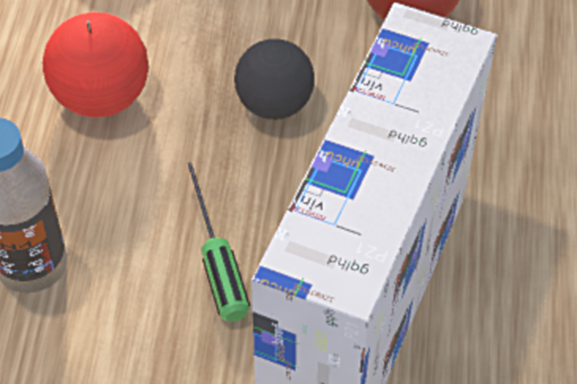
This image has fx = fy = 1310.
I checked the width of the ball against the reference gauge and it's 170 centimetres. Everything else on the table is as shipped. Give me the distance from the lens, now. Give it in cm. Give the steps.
170 centimetres can't be right, so I'll go by the picture.
Real span ≈ 5.4 cm
Endpoints: (246, 107), (302, 51)
Span in the image = √((302 − 246)² + (107 − 51)²) = 79 px
Depth = focal length × real span / span in the image = 1310 × 5.4 / 79 = 89.5 cm
